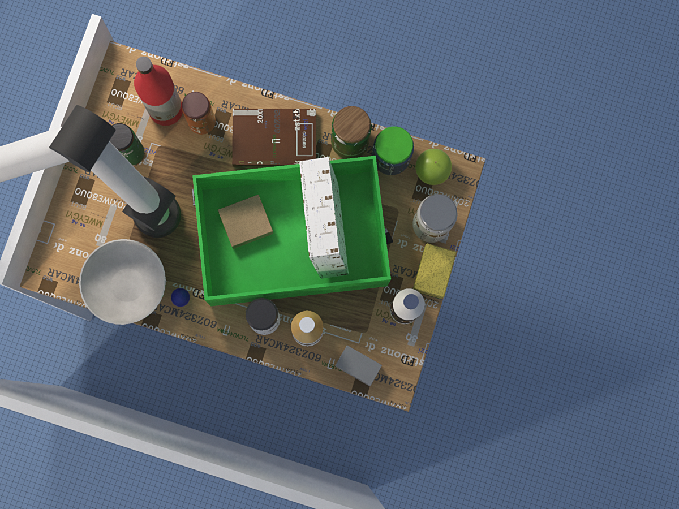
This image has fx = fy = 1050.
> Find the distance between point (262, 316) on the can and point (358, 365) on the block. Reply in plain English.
Point (262, 316) on the can and point (358, 365) on the block are 23 cm apart.
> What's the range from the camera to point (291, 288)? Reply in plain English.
In camera coordinates, point (291, 288) has a depth of 214 cm.
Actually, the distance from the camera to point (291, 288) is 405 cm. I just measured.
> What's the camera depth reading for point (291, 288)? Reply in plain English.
The camera is separated from point (291, 288) by 405 cm.
